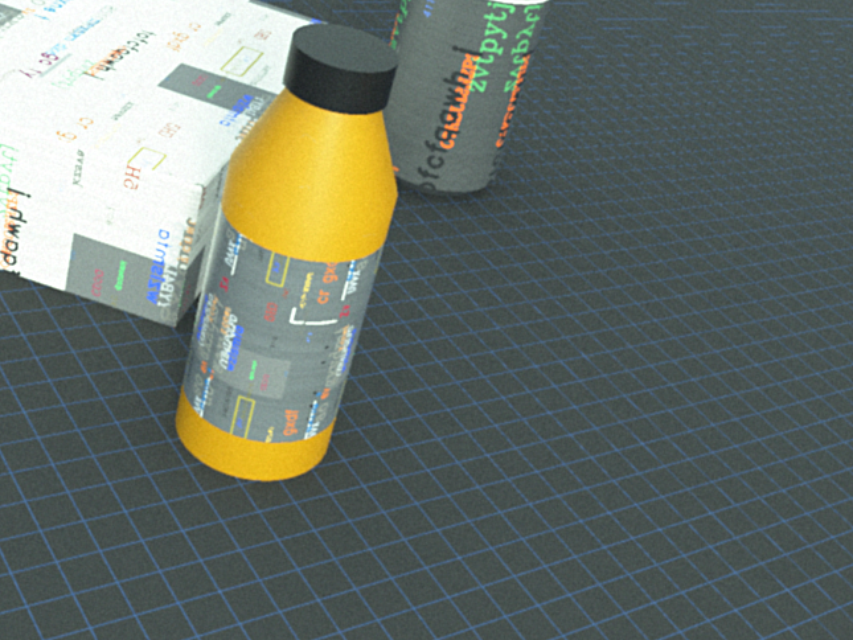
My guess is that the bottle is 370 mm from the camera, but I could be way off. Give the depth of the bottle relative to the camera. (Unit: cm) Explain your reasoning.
True size ≈ 4.7 cm
Edge pixels: (214, 234), (375, 270)
Size in pixels = √((375 - 214)² + (270 - 234)²) = 165 px
Focal length ≈ 1380 px
Distance from the camera = focal length × true size / size in pixels = 1380 × 4.7 / 165 = 39.3 cm
